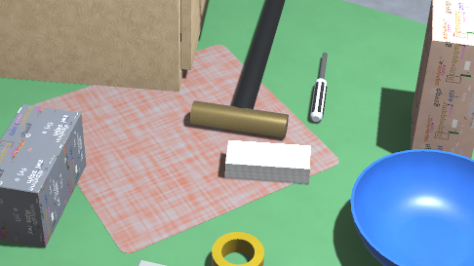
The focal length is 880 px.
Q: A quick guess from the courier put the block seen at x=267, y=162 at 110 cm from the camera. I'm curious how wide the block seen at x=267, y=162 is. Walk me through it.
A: Depth: about 95.6 cm
Edges: (266, 181), (269, 144)
Size in the image = sqrt((269 - 266)^2 + (181 - 144)^2) = 37 px
Real size = depth * size in the image / focal length = 95.6 * 37 / 880 = 4.0 cm
